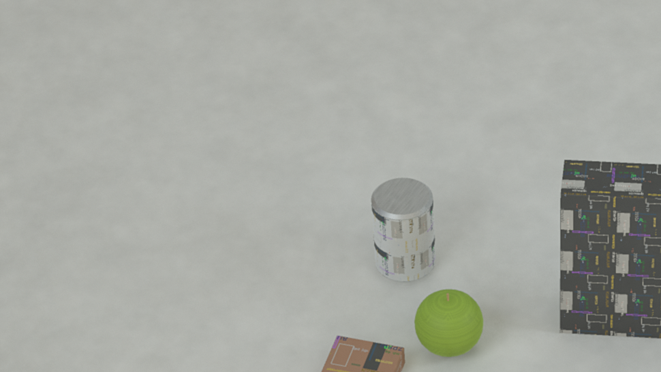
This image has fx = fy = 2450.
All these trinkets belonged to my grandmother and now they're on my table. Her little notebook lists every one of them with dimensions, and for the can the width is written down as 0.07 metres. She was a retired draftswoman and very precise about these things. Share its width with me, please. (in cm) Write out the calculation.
Real size = 7.0 cm, as given
Answer: 7.0 cm
